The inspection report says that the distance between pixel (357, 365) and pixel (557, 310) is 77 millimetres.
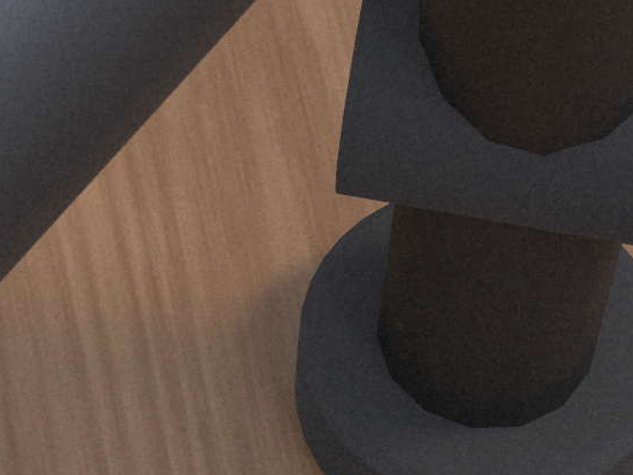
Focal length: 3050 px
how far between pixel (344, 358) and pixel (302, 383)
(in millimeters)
16
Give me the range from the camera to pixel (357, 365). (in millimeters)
832
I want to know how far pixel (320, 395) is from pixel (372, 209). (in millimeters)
90
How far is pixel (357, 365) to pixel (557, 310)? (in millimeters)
77
